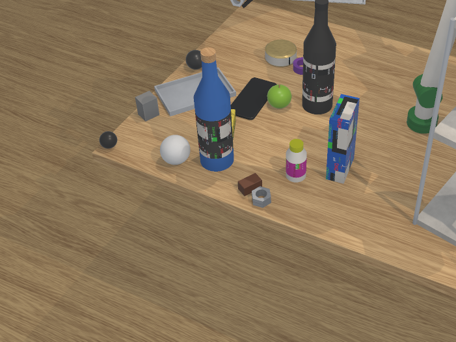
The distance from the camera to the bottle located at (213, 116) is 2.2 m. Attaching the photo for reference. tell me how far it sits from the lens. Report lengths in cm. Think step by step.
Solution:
Distance from the camera ≈ 220.0 cm, as given
So the depth is 220.0 cm.
